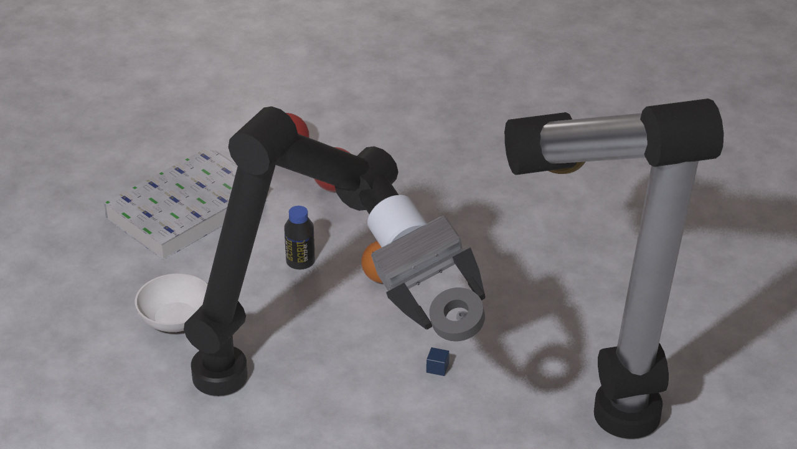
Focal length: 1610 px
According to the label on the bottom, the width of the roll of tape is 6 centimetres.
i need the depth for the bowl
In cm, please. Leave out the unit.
223
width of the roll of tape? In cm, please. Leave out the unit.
6
